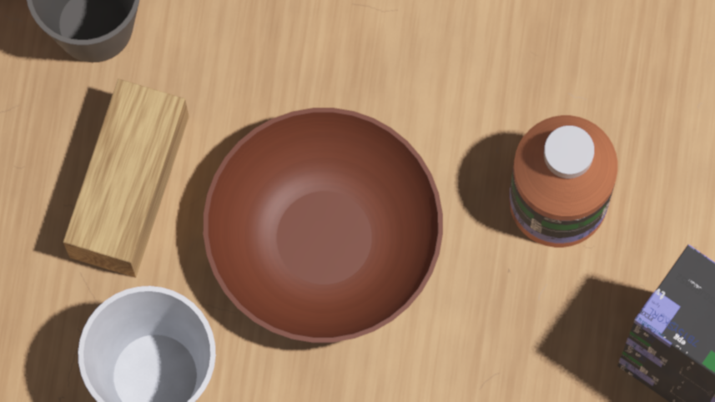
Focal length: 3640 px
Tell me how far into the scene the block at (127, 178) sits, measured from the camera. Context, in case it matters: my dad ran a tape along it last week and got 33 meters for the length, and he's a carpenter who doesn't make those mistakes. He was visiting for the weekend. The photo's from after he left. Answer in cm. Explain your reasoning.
33 meters can't be right, so I'll go by the picture.
Real size ~ 11.8 cm
Edges: (97, 266), (156, 90)
Apparent size = sqrt((156 - 97)**2 + (266 - 90)**2) = 186 px
Depth = focal length * real size / apparent size = 3640 * 11.8 / 186 = 230.9 cm
